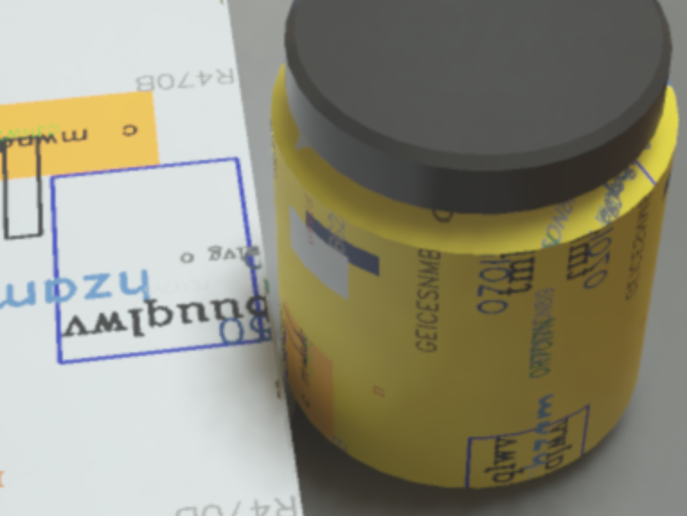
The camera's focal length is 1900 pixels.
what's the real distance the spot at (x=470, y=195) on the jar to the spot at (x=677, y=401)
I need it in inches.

4.1 inches

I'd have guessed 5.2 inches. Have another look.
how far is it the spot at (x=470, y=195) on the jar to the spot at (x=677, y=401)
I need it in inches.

4.1 inches

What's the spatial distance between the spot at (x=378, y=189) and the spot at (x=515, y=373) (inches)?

2 inches

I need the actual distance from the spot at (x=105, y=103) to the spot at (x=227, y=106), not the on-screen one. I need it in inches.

1.2 inches

